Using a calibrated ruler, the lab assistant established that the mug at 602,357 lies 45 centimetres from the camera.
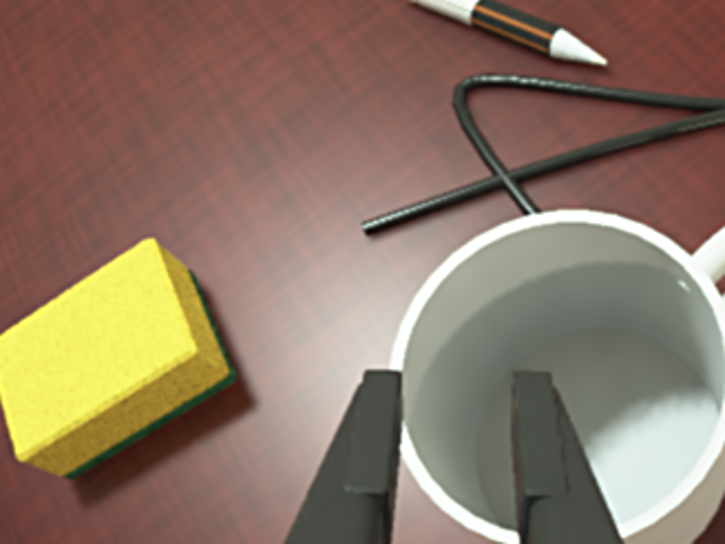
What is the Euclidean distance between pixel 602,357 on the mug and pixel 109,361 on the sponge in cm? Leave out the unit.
24.7
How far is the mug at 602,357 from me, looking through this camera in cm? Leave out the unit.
45
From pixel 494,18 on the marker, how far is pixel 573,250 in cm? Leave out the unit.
20.9
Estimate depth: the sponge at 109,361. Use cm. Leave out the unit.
49
